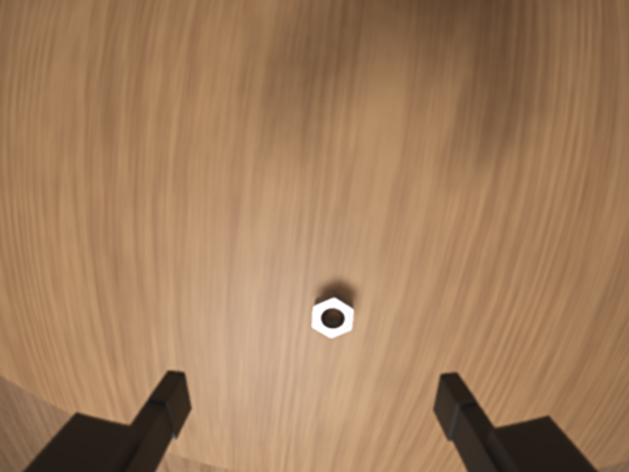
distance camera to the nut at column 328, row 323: 173 millimetres
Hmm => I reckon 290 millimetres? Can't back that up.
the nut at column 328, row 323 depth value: 173 millimetres
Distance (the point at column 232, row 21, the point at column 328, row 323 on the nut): 160 millimetres
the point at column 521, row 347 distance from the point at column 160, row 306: 216 millimetres
